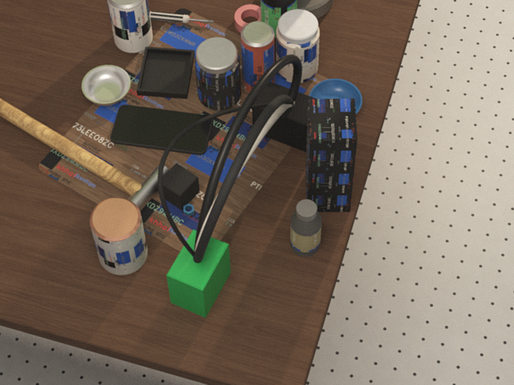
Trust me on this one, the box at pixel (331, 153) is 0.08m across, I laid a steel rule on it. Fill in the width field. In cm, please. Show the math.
Real span = 8.0 cm (as stated)
So the width is 8.0 cm.
